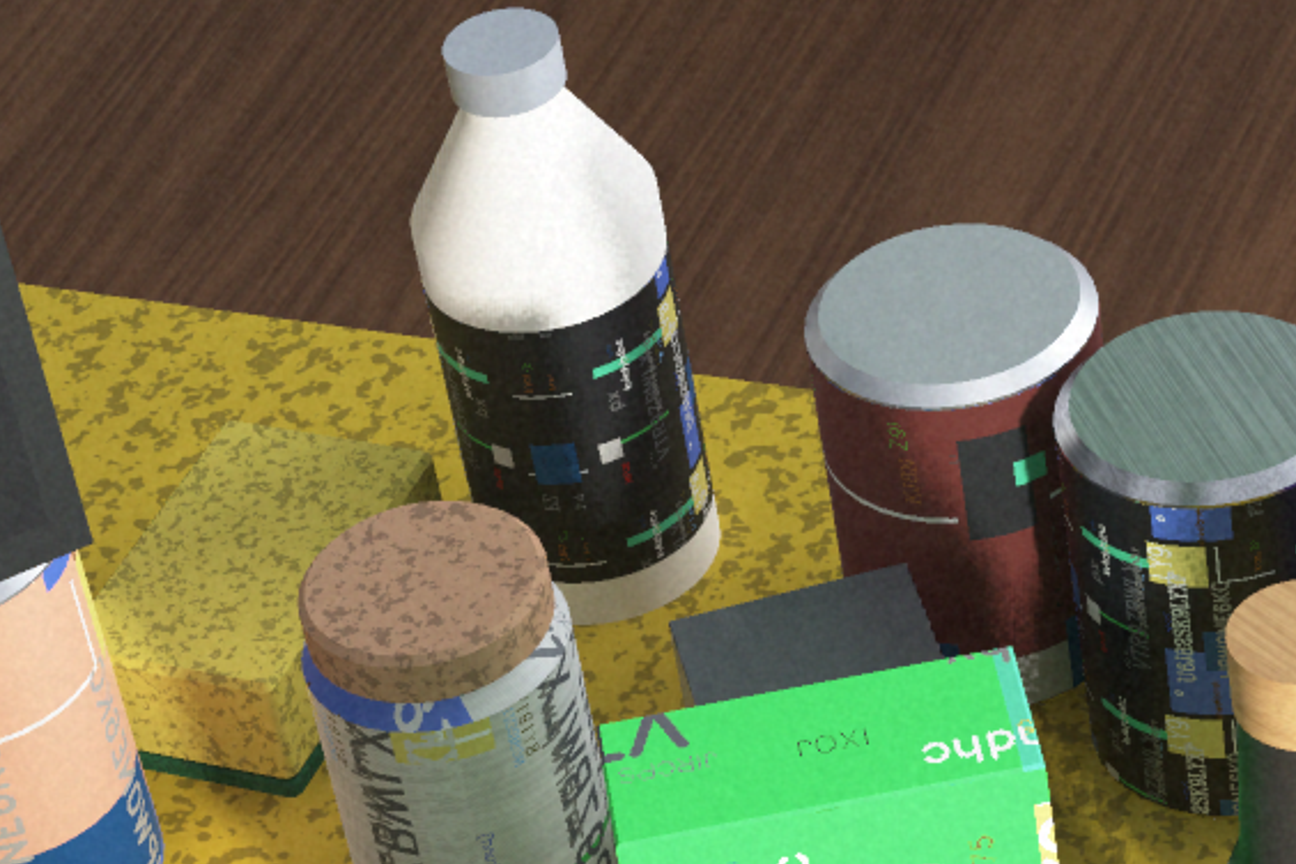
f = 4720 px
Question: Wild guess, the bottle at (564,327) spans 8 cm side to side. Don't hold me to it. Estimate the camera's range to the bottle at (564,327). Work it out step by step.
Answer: Real size ≈ 6.4 cm
Edges: (436, 338), (675, 293)
Size in pixels = √((675 − 436)² + (338 − 293)²) = 243 px
Depth = focal length × real size / size in pixels = 4720 × 6.4 / 243 = 124.3 cm
